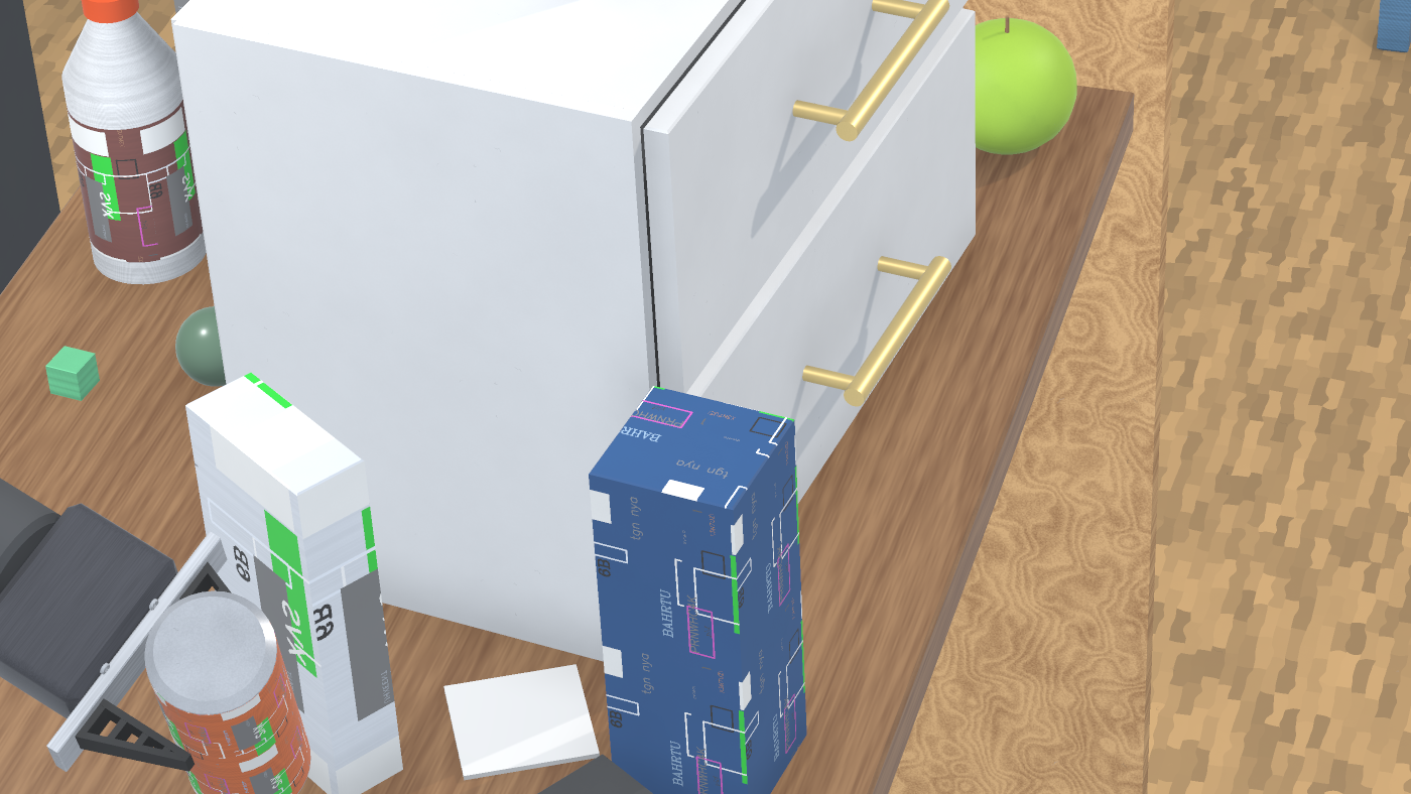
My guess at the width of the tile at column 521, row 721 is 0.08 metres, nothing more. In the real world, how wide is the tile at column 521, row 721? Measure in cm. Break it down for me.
Depth ≈ 185.9 cm
Edge pixels: (453, 733), (588, 710)
Apparent size = √((588 - 453)² + (733 - 710)²) = 137 px
Focal length ≈ 3890 px
Actual size = depth · apparent size / focal length = 185.9 · 137 / 3890 = 6.5 cm
